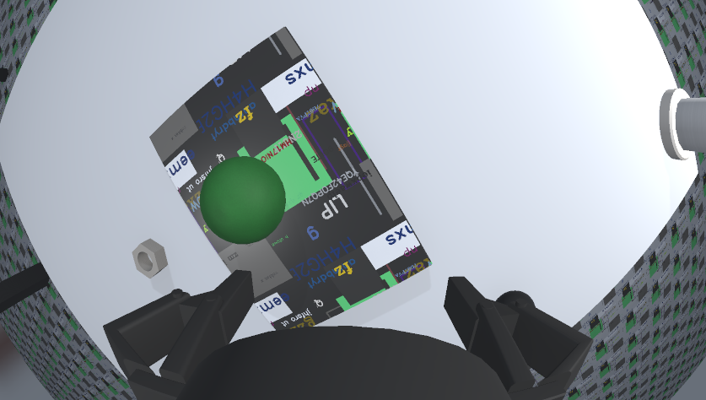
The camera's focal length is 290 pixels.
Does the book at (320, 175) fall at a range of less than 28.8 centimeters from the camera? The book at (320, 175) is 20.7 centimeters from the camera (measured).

Yep

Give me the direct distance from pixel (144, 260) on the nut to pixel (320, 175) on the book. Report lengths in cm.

Roughly 20.6 centimeters

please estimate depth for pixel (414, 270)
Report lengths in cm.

Roughly 22 centimeters

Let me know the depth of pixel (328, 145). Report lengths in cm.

Roughly 20.3 centimeters

